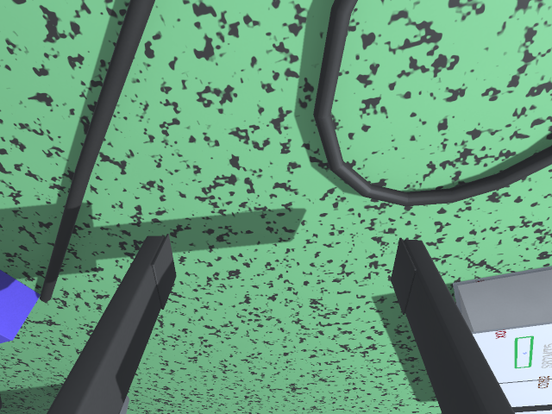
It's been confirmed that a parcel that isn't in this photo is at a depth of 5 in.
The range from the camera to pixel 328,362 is 10.3 in.
